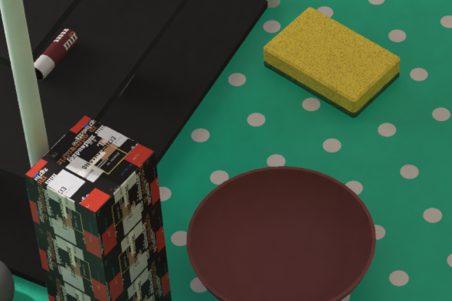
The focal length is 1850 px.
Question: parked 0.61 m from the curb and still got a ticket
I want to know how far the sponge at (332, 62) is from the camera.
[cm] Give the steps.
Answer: True span: about 11.1 cm
Opposite edges: (281, 32), (382, 91)
Span in pixels = sqrt((382 - 281)^2 + (91 - 32)^2) = 117 px
Distance from the camera = focal length * true span / span in pixels = 1850 * 11.1 / 117 = 175.5 cm
